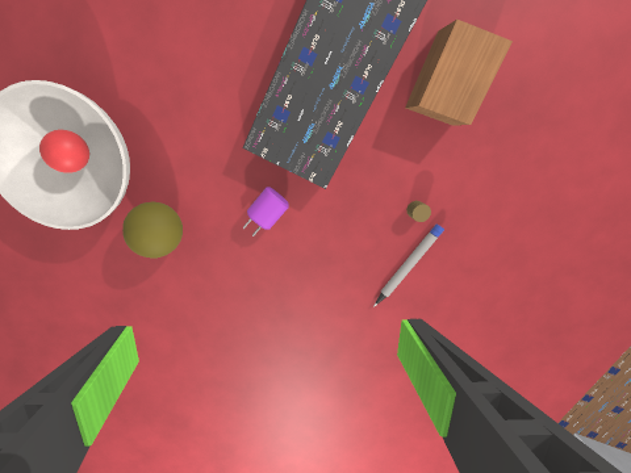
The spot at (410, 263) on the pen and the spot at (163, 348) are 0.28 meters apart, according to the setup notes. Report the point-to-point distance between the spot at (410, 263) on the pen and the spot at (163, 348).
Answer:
0.28 meters
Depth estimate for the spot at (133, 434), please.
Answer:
0.38 meters
